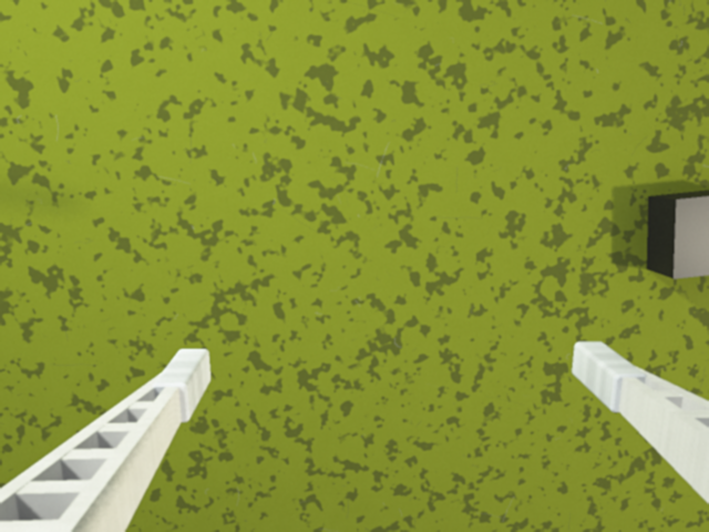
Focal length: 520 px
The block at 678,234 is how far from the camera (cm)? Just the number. 24.4
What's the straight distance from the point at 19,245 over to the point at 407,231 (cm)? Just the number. 18.8
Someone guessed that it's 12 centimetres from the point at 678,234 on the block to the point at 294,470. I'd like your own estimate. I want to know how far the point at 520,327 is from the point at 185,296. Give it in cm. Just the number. 17.2
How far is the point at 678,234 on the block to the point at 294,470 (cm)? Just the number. 22.7
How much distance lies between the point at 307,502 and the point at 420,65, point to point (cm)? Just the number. 23.5
